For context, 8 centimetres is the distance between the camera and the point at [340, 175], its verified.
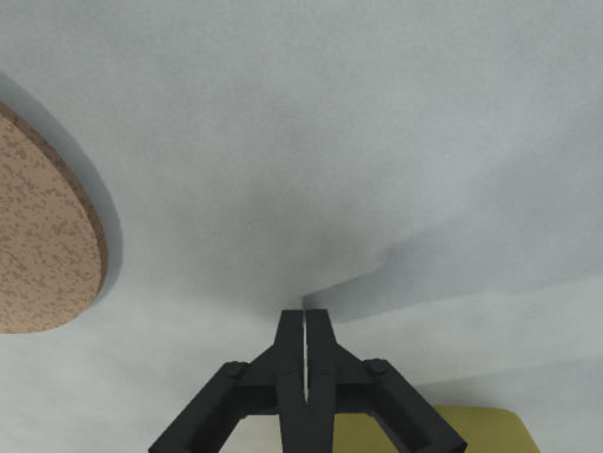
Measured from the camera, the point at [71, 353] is 12 centimetres away.
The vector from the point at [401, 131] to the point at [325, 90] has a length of 2 centimetres.
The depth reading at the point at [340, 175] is 8 centimetres.
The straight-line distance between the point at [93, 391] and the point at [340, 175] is 15 centimetres.
